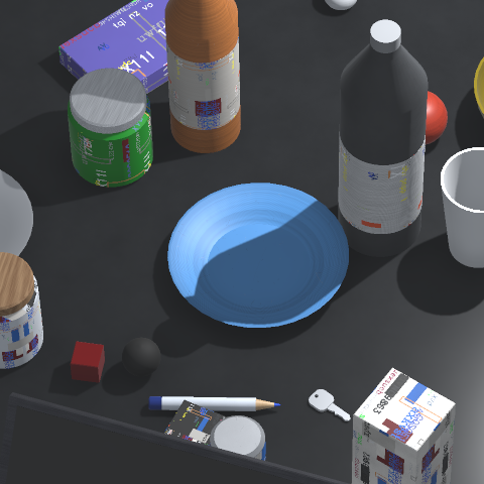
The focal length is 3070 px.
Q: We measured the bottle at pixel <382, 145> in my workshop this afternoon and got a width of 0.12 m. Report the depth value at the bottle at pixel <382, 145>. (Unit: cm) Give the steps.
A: Real span ≈ 12.0 cm, as given
Endpoints: (339, 137), (424, 139)
Apparent span = √((424 - 339)² + (139 - 137)²) = 85 px
Distance = focal length × real span / apparent span = 3070 × 12.0 / 85 = 433.4 cm
